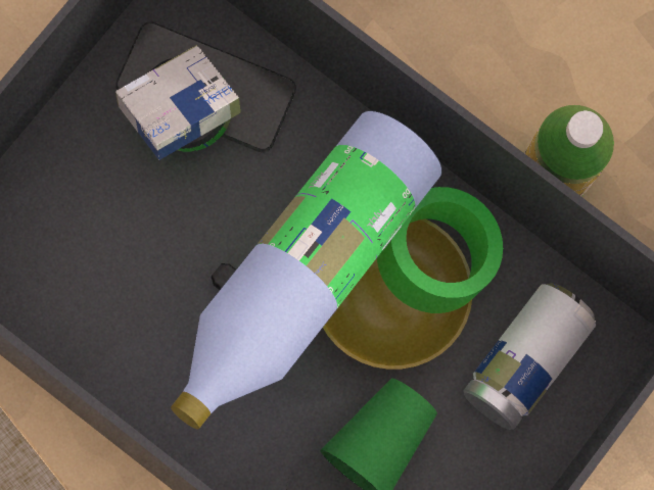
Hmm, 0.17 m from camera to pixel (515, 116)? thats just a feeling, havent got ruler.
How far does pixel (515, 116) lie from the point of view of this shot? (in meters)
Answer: 2.15 m
